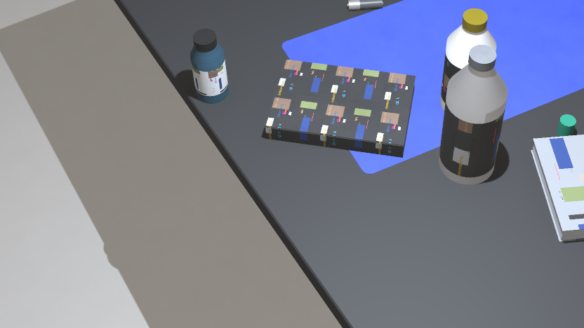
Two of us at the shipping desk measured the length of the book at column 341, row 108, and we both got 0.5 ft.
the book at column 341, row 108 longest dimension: 0.5 ft
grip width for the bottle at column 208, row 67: 0.1 ft
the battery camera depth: 3.8 ft
